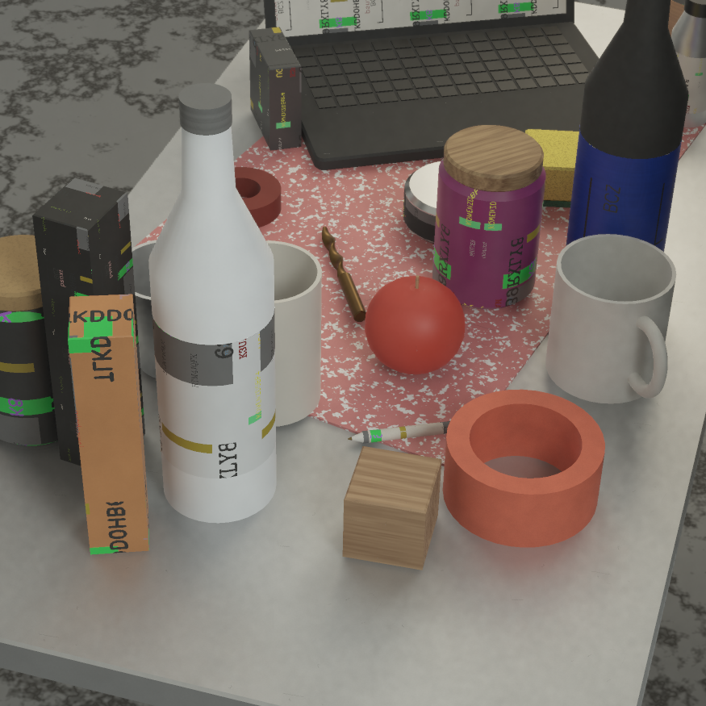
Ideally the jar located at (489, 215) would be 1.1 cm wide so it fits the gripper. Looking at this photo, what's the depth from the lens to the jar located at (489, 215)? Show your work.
Real size ≈ 8.0 cm
Opposite edges: (436, 211), (541, 222)
Size in pixels = √((541 - 436)² + (222 - 211)²) = 106 px
Focal length ≈ 1730 px
Distance from the camera = focal length · real size / size in pixels = 1730 · 8.0 / 106 = 130.6 cm
